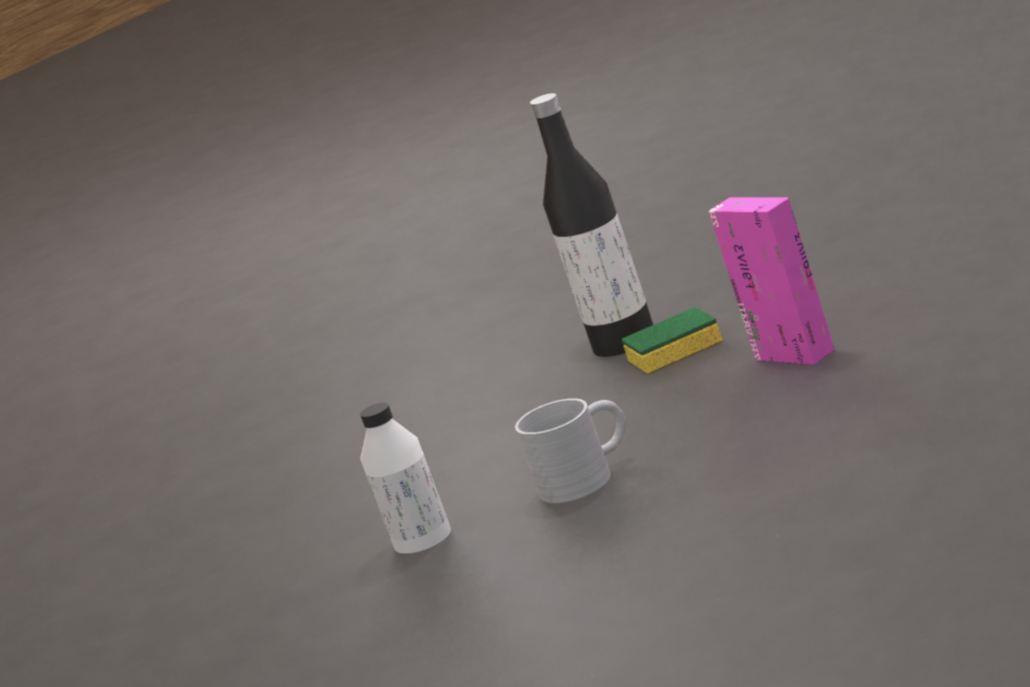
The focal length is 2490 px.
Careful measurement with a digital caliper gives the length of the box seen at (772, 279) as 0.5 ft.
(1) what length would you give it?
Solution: 0.5 ft
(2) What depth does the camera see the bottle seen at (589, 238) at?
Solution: Approx. 7.5 ft
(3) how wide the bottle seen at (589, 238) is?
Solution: Approx. 0.2 ft
